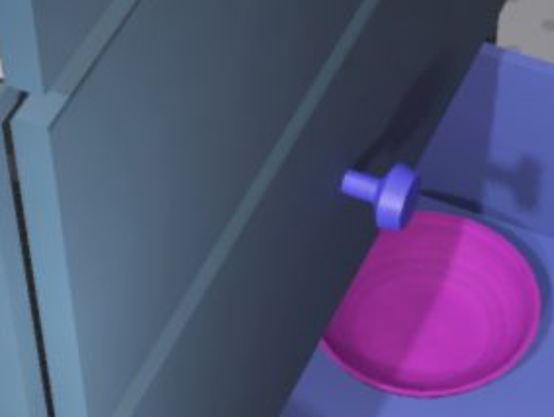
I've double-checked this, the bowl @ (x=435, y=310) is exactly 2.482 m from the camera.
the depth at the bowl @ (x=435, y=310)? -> I'll go with the given 2.482 m.
